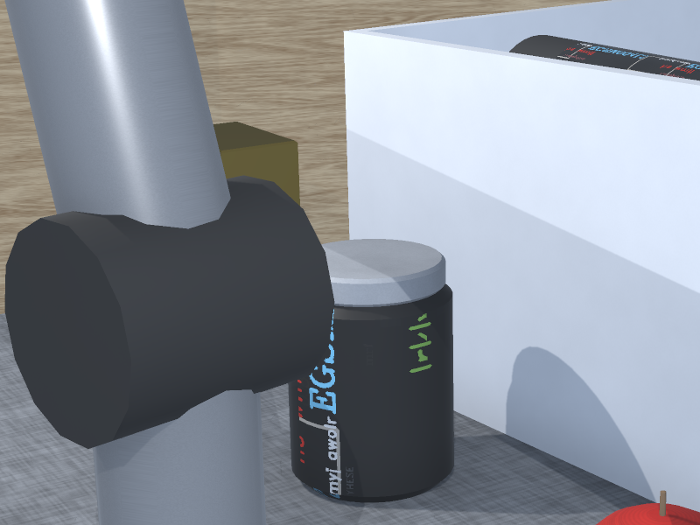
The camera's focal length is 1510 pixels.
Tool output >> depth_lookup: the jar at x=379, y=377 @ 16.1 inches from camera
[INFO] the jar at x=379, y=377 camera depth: 16.1 inches
